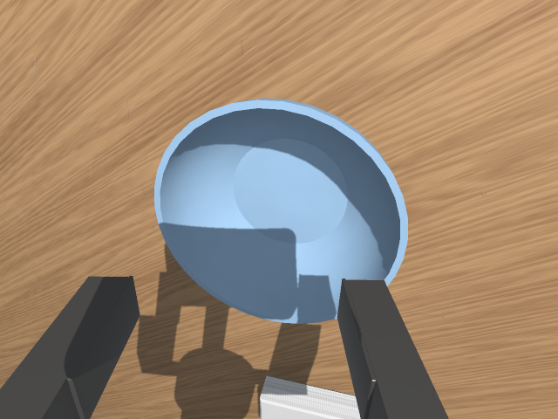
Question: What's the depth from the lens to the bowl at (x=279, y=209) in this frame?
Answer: 19.2 centimetres

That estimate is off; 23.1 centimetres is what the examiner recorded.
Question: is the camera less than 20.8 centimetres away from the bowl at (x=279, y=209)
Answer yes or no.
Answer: no

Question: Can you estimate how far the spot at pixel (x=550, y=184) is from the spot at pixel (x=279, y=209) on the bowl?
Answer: 15.2 centimetres

